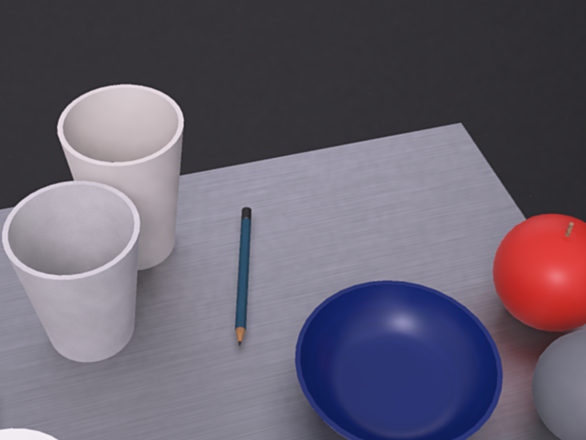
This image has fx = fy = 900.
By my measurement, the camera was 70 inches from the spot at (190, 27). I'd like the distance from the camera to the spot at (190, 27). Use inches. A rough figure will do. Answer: 70 inches
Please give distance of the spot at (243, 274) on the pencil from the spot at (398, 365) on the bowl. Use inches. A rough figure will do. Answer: approx. 3 inches
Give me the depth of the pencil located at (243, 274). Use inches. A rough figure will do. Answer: approx. 17 inches
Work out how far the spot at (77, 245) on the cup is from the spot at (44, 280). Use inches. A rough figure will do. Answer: approx. 2 inches
